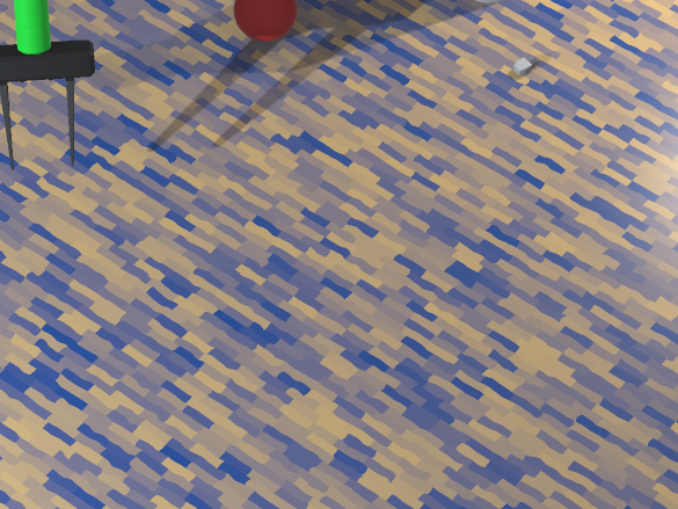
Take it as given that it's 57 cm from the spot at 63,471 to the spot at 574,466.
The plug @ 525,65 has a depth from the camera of 382 cm.
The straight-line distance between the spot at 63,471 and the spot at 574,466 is 57 cm.
